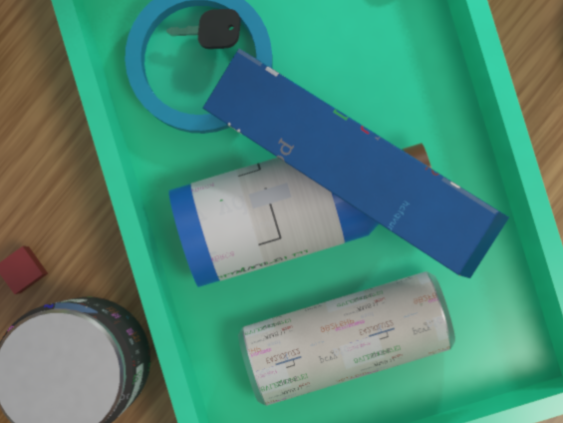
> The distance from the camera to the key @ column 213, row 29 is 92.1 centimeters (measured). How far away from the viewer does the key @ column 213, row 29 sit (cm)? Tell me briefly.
The camera is 92.1 centimetres from the key @ column 213, row 29.
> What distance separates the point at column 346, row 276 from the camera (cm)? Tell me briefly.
That's 94.4 centimetres.
